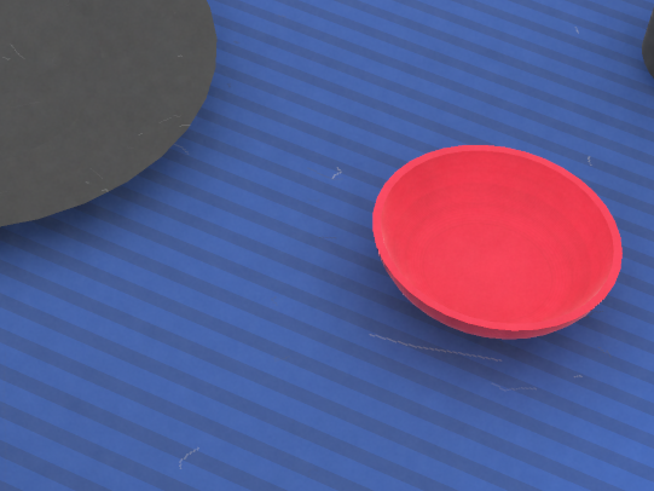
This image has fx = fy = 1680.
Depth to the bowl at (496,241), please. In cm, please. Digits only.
62.3

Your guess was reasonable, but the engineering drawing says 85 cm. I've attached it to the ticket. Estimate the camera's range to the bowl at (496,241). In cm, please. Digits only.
85

